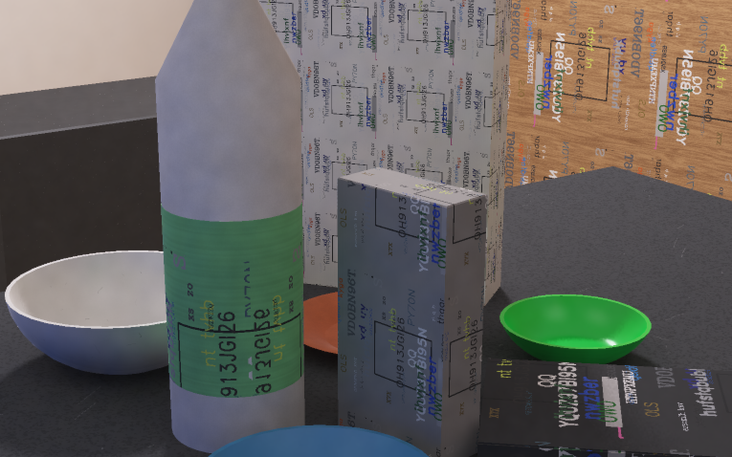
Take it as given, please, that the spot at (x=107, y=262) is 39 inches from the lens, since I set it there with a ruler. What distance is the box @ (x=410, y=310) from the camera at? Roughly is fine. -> Roughly 30 inches
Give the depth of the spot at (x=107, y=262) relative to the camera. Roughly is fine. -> 39 inches
